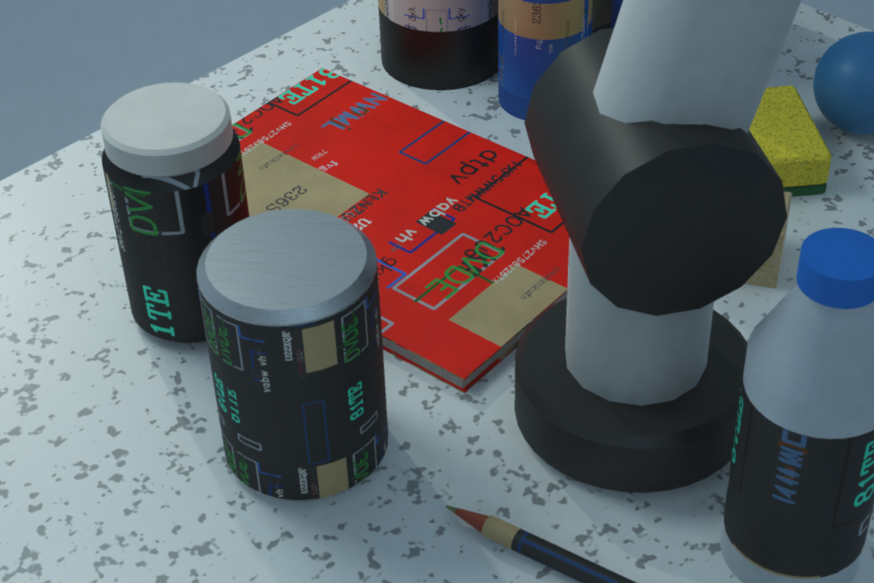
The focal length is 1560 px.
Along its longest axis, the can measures 13 centimeters.
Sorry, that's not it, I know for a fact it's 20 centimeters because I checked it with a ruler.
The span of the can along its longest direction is 20 centimeters.
